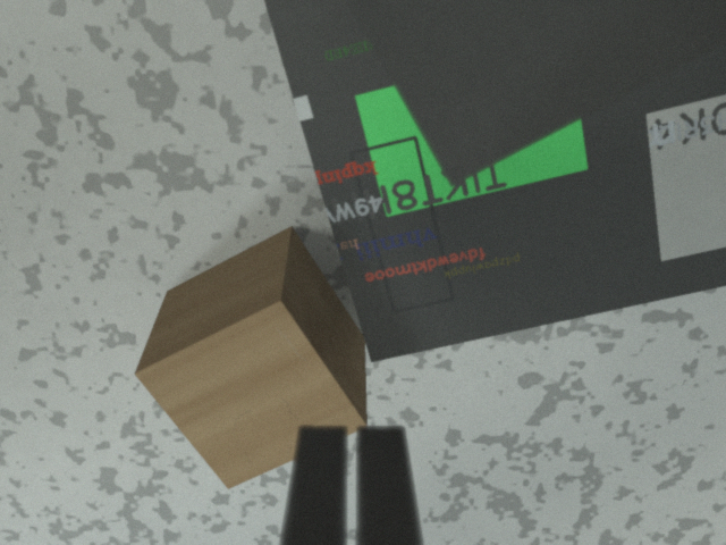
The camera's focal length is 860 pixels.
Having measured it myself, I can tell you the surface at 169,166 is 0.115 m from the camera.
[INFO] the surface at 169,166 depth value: 0.115 m
